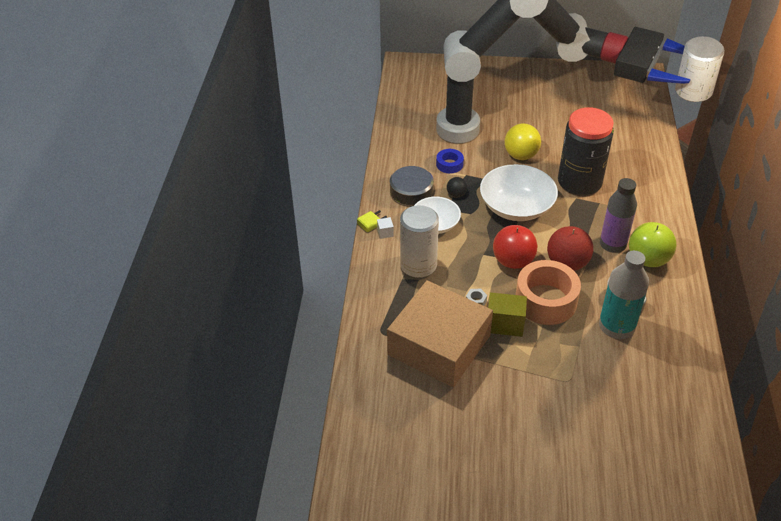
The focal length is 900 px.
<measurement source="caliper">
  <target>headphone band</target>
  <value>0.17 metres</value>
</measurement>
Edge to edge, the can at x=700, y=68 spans 0.07 metres.
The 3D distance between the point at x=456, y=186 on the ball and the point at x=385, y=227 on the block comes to 0.17 metres.
